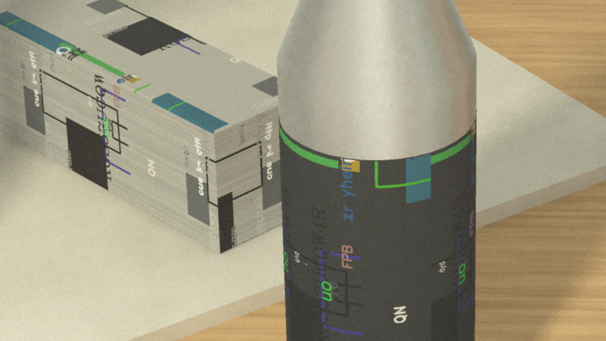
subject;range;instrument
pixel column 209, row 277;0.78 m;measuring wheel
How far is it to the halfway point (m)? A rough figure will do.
0.39
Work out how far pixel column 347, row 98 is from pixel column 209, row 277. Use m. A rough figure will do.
0.15
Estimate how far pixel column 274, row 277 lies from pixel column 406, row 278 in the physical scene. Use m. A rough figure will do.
0.12
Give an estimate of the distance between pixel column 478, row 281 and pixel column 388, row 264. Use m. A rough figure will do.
0.13
